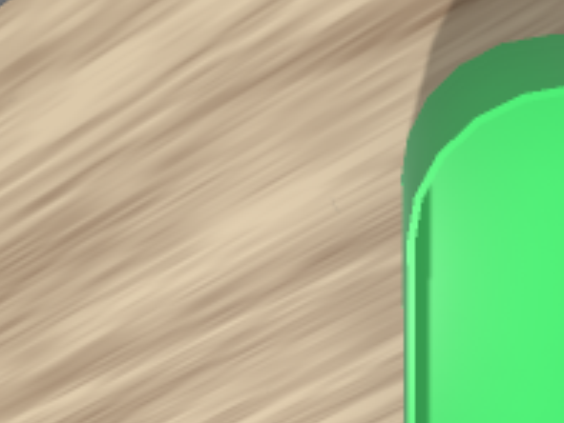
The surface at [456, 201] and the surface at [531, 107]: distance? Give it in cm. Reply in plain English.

I'd say 3.5 centimeters.

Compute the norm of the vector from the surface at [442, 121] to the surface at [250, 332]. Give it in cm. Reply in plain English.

They're about 10.2 centimeters apart.

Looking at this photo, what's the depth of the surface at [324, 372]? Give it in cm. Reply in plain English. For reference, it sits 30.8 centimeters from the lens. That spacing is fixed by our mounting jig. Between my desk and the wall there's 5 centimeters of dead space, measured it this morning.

It's 30.8 centimeters away.

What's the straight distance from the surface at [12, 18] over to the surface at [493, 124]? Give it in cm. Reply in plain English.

Straight line: 13.3 centimeters.

